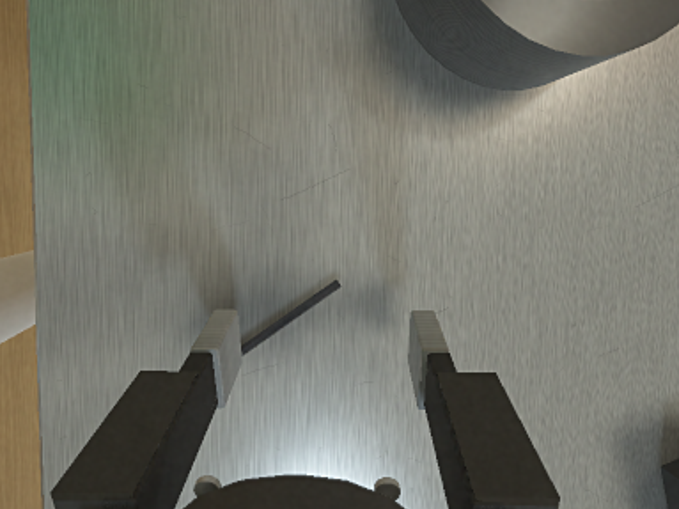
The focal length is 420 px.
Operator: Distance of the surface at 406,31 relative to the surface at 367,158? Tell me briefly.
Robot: Looks like 57mm.
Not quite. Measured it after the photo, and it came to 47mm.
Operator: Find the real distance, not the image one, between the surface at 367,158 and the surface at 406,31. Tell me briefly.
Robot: 47mm, as you mentioned.
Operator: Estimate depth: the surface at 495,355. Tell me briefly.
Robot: 166mm from the camera.
